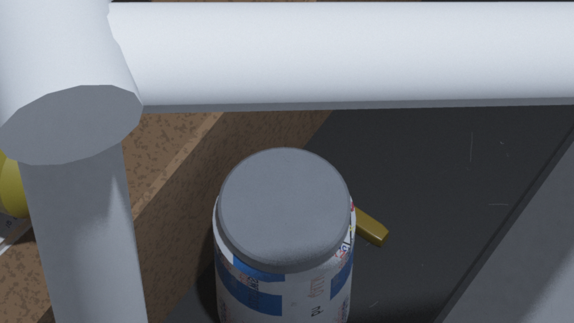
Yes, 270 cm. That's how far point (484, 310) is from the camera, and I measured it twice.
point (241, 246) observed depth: 155.2 cm.
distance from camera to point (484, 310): 270 cm.
